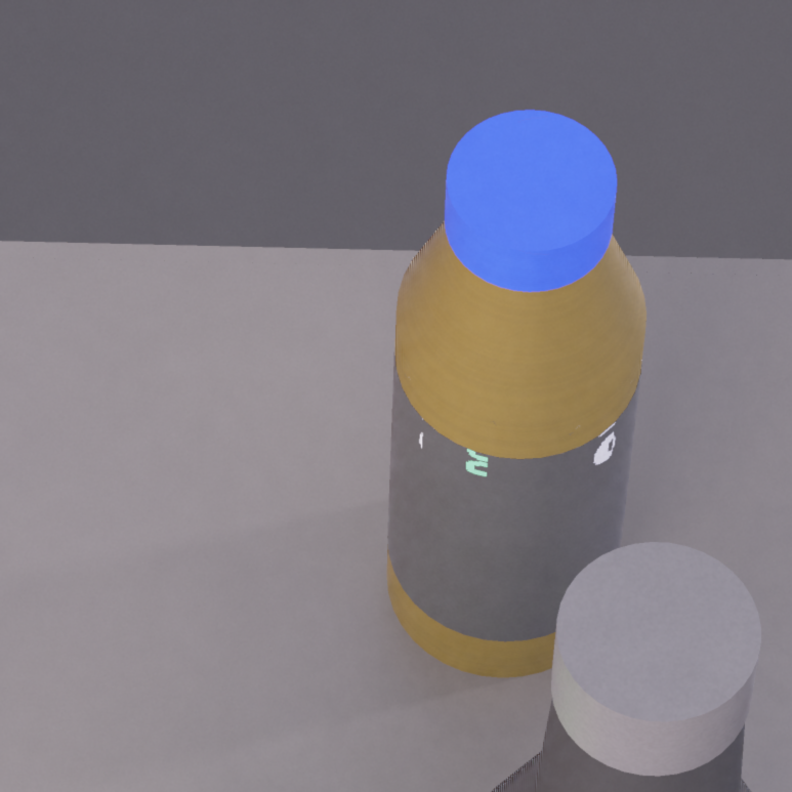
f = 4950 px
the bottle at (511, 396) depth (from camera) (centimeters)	89.2
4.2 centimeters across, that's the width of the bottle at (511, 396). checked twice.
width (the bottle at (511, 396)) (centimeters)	4.2
